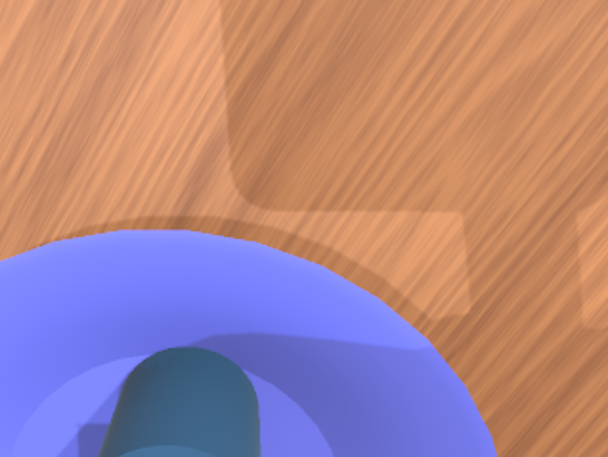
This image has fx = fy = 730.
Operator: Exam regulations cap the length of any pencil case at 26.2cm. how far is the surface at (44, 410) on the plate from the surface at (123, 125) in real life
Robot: Measured point to point, the surface at (44, 410) on the plate and the surface at (123, 125) are 6.4cm apart.
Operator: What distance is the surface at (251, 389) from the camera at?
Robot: The distance between the lens and the surface at (251, 389) is 14.8cm.
